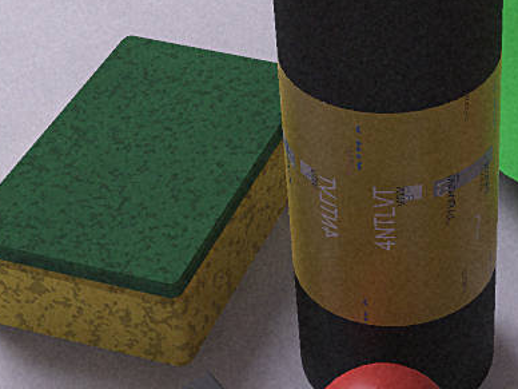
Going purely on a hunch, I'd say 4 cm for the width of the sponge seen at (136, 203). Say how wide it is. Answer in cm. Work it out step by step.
Depth ≈ 50.2 cm
Edges: (41, 137), (250, 264)
Size in the image = √((250 - 41)² + (264 - 137)²) = 245 px
Focal length ≈ 1540 px
Real size = depth · size in the image / focal length = 50.2 · 245 / 1540 = 8.0 cm
